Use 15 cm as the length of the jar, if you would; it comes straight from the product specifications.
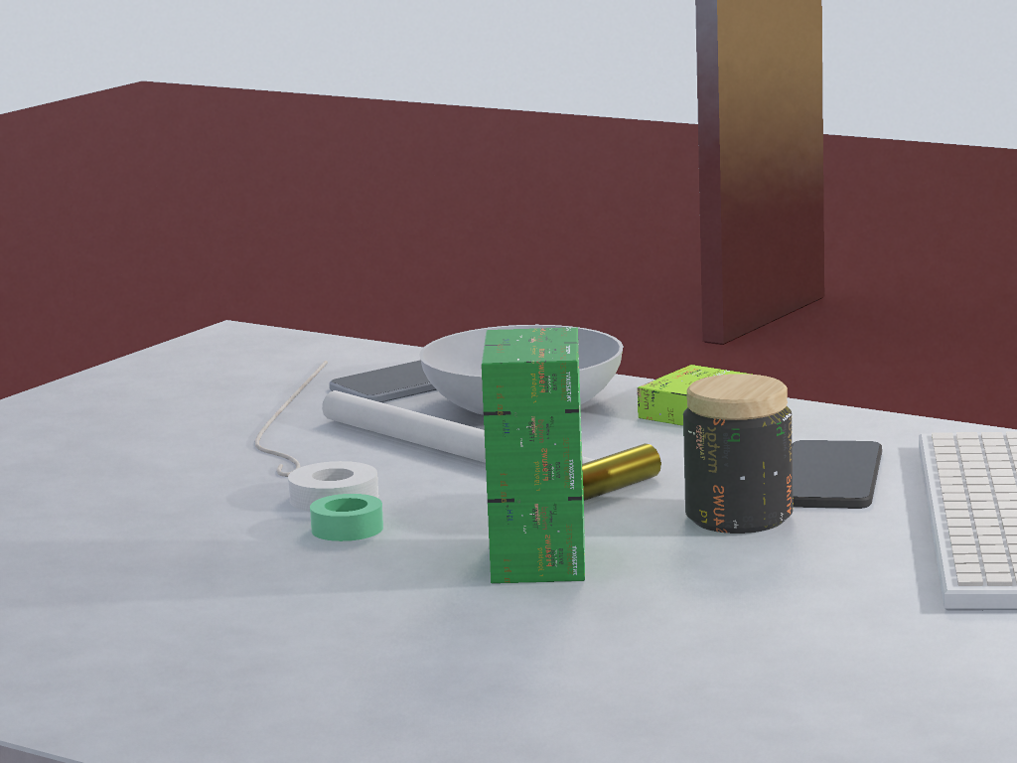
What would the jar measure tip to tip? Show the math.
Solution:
Actual size = 15.0 cm (as stated)
So the length is 15.0 cm.
